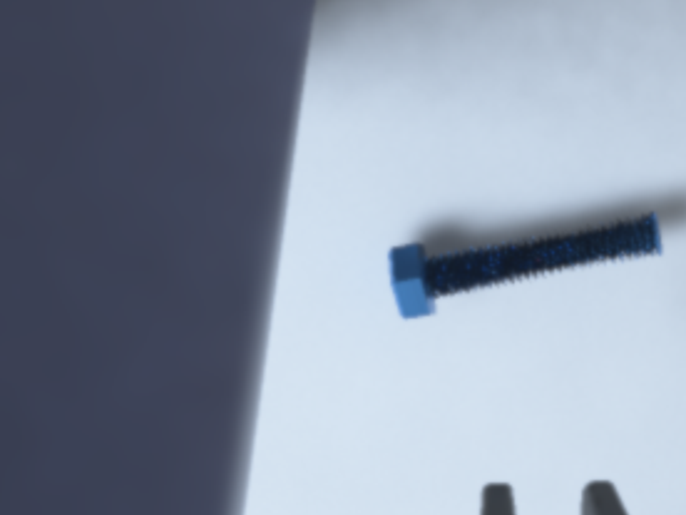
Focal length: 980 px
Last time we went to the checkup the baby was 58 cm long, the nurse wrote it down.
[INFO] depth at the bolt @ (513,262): 12 cm
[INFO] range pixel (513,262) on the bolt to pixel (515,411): 3 cm
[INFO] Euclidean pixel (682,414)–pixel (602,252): 3 cm
